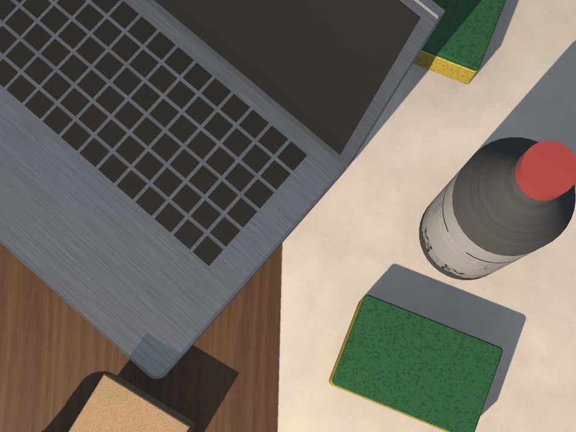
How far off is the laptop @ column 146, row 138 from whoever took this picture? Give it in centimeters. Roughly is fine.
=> 71 cm
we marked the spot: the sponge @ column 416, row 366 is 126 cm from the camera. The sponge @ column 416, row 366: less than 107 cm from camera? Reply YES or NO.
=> NO
